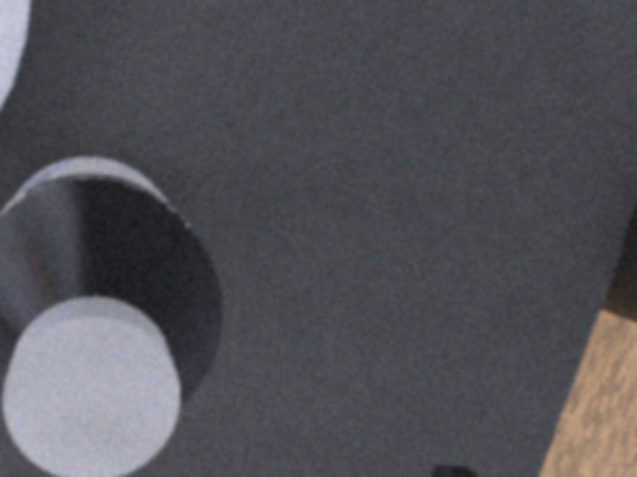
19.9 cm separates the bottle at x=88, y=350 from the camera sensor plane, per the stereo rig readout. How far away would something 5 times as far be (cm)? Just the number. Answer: 99.5
